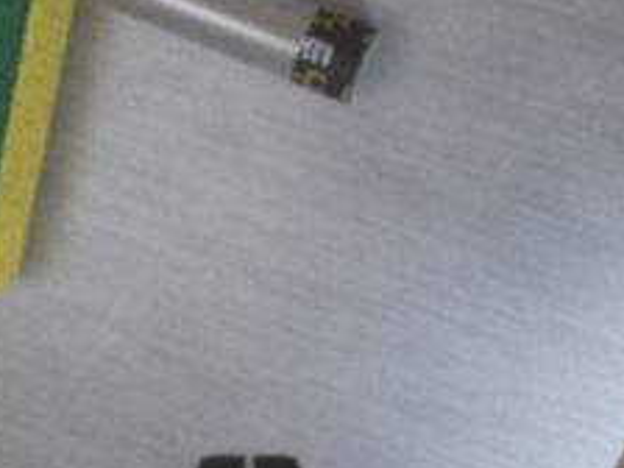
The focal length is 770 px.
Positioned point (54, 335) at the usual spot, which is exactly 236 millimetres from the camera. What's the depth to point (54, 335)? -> You said it's 236 millimetres.
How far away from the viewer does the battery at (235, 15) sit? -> 179 millimetres.
